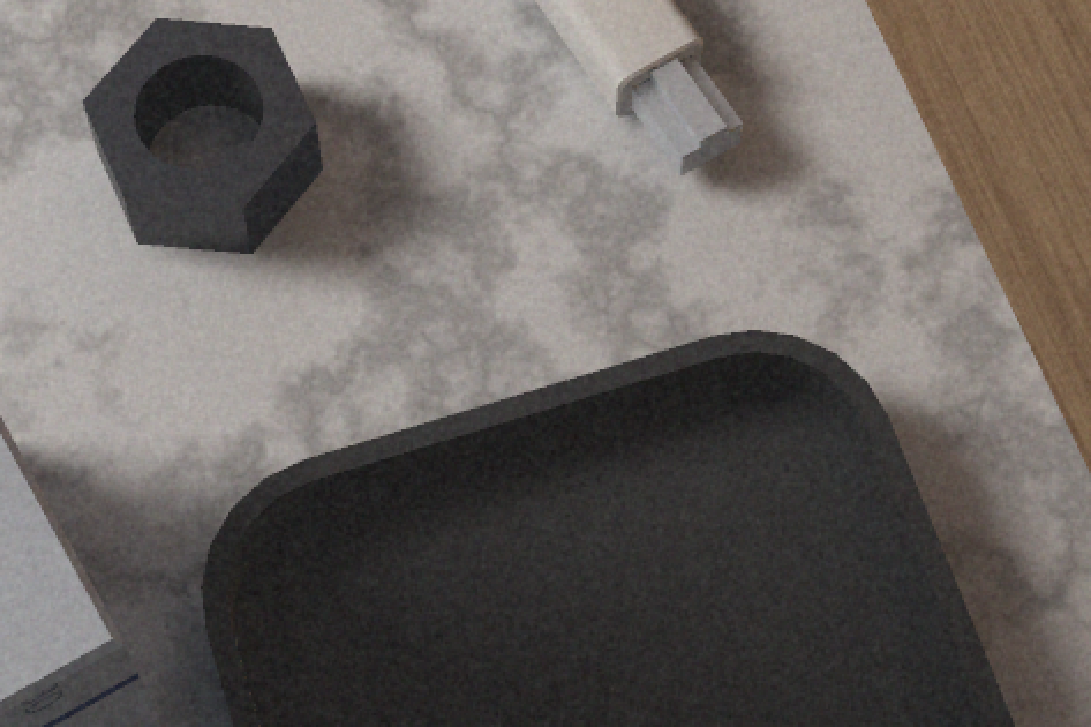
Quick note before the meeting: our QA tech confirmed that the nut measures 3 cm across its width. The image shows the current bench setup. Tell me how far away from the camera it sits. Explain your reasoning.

True size = 3.0 cm (your figure)
Opposite edges: (108, 177), (301, 93)
Size in the image = √((301 − 108)² + (177 − 93)²) = 210 px
Focal length ≈ 2800 px
Depth = focal length × true size / size in the image = 2800 × 3.0 / 210 = 40.0 cm
